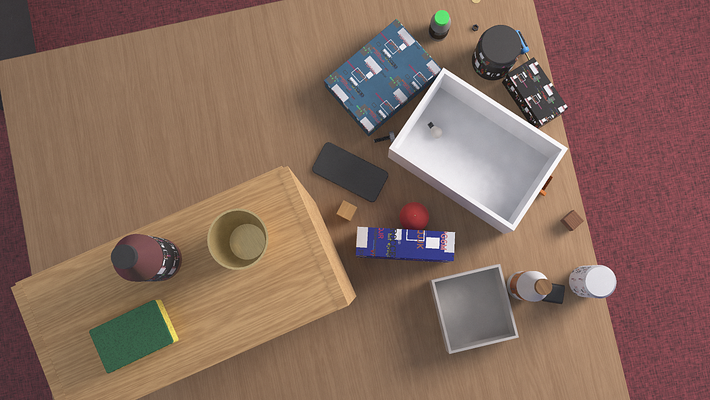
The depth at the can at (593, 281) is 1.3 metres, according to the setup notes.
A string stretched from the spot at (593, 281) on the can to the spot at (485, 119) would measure 0.3 metres.
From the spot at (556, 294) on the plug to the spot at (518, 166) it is 0.2 metres.
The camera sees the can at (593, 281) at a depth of 1.3 metres.
